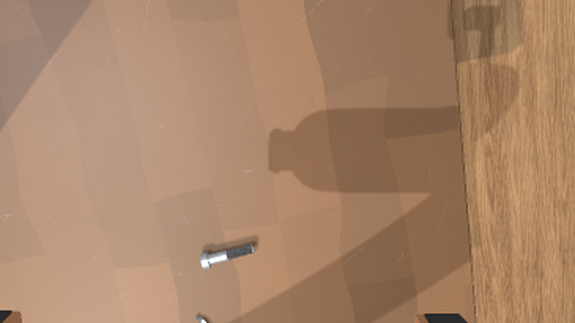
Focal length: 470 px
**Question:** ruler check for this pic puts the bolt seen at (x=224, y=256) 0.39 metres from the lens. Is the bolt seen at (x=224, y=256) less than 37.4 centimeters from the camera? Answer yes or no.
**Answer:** No

